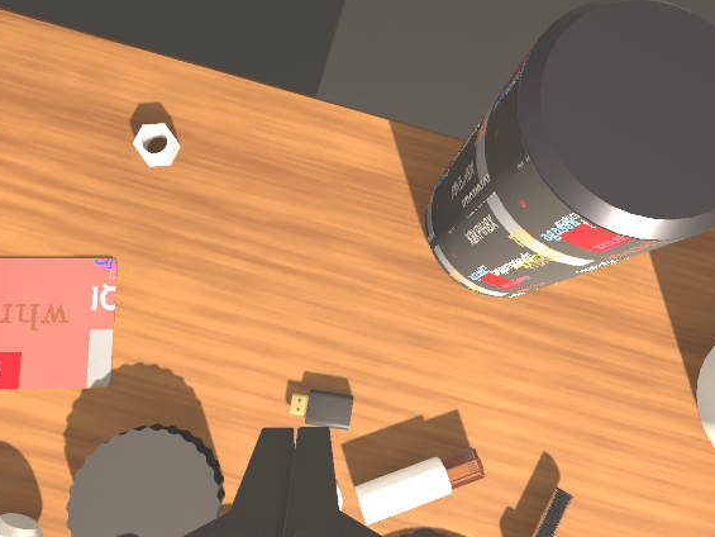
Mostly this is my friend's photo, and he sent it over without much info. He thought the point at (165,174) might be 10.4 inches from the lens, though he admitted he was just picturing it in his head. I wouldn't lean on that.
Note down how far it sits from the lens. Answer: 10 inches.
